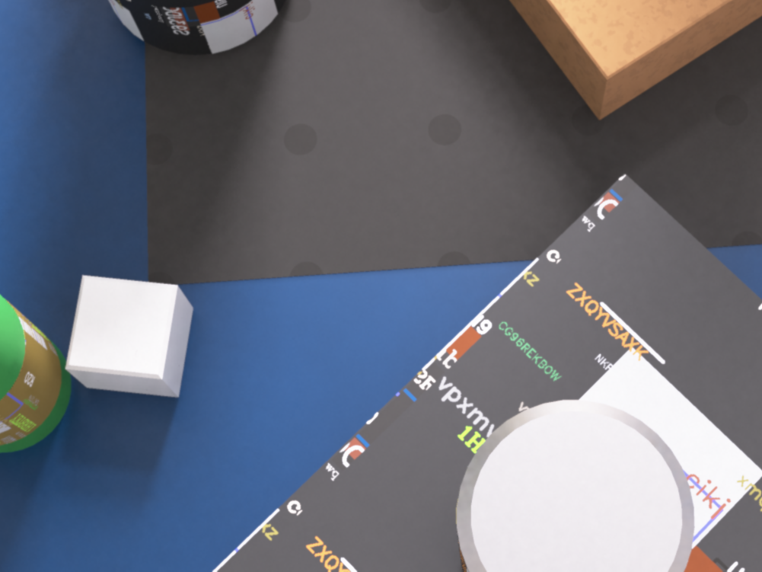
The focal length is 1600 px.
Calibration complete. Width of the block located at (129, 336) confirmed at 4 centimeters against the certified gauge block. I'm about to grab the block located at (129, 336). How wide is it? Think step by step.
Actual size ~ 4.0 cm (as stated)
There's nothing to calculate: the width is 4.0 cm.
